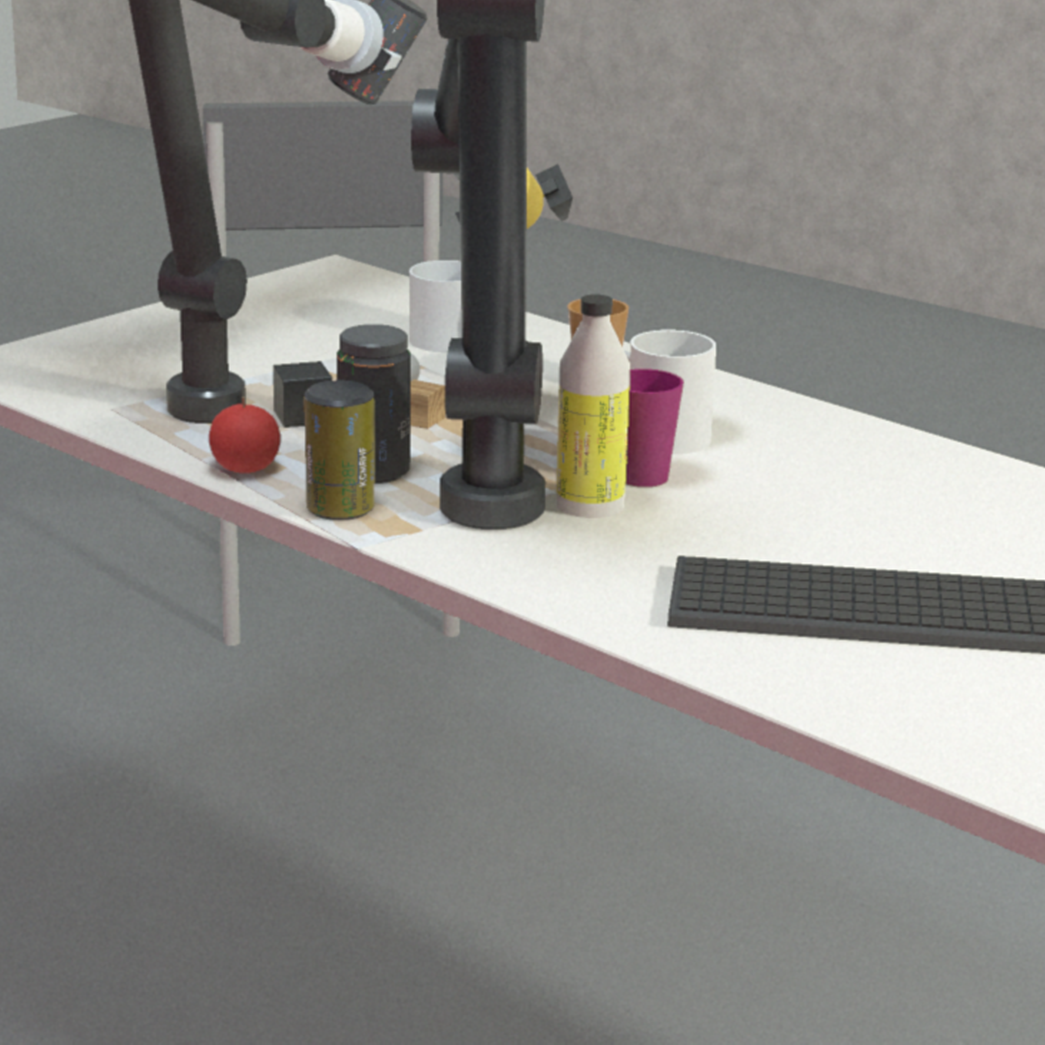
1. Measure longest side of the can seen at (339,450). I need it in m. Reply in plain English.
Roughly 0.13 meters at its longest.
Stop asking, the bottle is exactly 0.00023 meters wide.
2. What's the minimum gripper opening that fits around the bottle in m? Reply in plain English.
0.00023 meters can't be right. It looks like about 0.07 meters.
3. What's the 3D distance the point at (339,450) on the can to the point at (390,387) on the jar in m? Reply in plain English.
Roughly 0.11 meters in a straight line.
